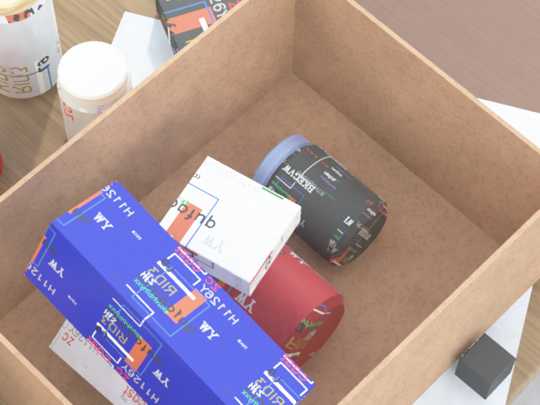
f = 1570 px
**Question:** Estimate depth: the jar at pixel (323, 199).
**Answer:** 51.2 in.

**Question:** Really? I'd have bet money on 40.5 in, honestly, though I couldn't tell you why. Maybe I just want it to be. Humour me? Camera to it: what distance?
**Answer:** 51.2 in.

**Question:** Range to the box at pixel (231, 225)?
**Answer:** 47.7 in.

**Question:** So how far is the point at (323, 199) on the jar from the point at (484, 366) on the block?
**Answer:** 7.5 in.

